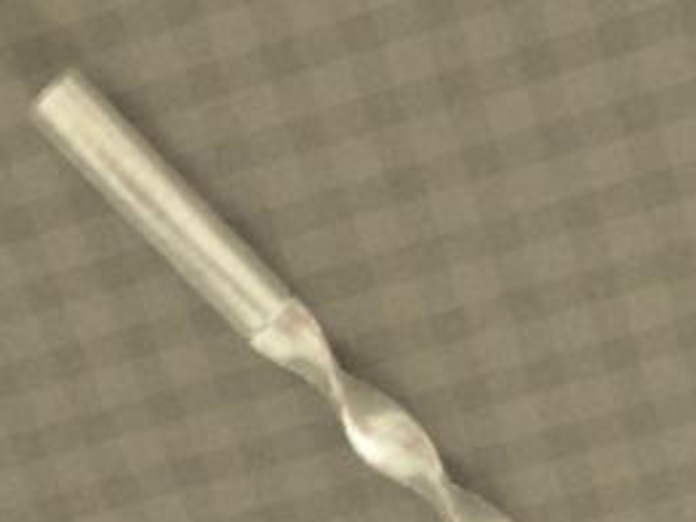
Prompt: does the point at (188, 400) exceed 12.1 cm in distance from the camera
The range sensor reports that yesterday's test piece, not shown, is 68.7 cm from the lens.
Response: yes

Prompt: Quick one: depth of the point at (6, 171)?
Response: I'd say 18.3 cm.

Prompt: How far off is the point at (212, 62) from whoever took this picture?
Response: Close to 17.8 cm.

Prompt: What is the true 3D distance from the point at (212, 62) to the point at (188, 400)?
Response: It's about 5.4 cm.

